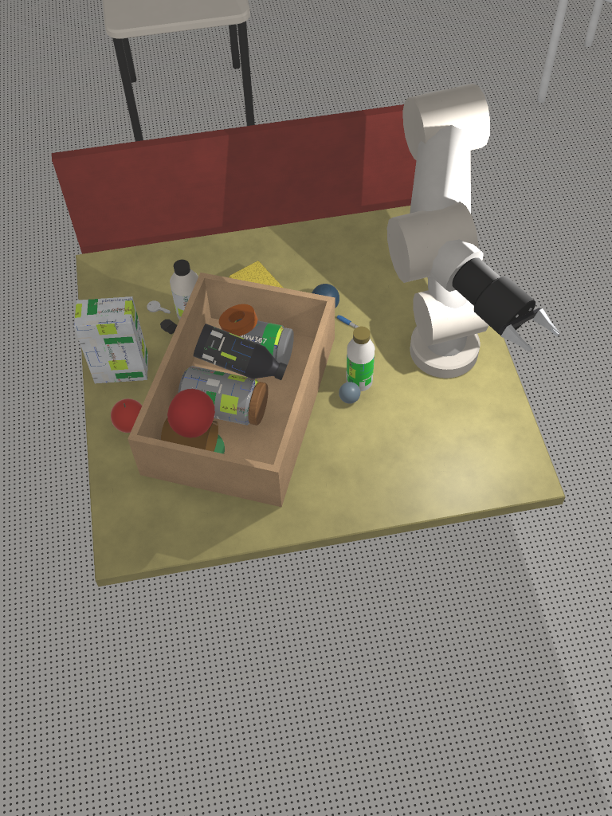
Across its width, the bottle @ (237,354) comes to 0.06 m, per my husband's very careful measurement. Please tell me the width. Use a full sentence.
Measured across, the bottle @ (237,354) comes to 0.06 m.

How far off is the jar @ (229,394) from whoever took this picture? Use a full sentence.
Relative to the camera, the jar @ (229,394) sits at a depth of 1.58 m.

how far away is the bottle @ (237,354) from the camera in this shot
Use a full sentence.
Seen from the camera, the bottle @ (237,354) lies at a depth of 1.56 m.

